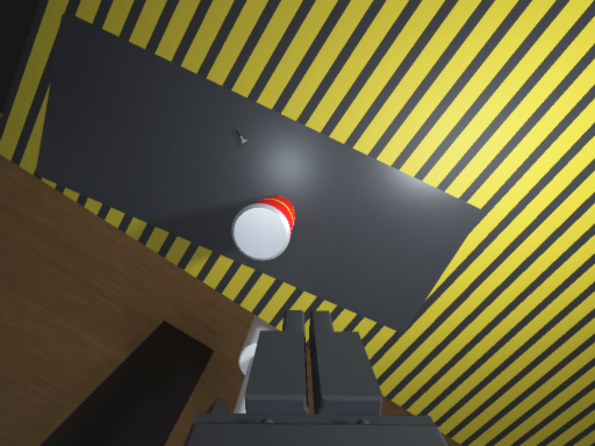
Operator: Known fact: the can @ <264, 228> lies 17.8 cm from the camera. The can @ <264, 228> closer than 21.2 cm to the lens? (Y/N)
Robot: Y.
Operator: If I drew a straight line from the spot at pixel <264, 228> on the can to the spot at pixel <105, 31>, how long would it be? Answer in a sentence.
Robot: I get 28.8 cm.
